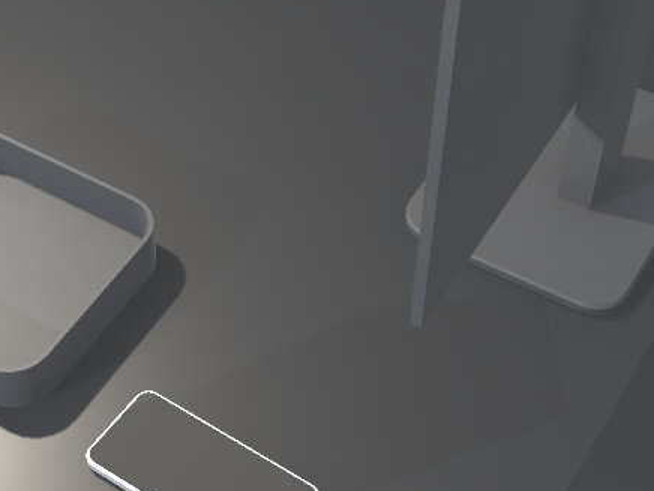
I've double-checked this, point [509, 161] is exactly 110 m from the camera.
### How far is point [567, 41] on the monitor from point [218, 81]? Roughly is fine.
About 34 centimetres

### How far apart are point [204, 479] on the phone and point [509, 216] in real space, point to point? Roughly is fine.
About 31 centimetres

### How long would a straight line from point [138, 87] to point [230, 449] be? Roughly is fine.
About 35 centimetres

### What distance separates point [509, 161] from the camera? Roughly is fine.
Roughly 108 centimetres. The 110 m figure must have the wrong number or unit.

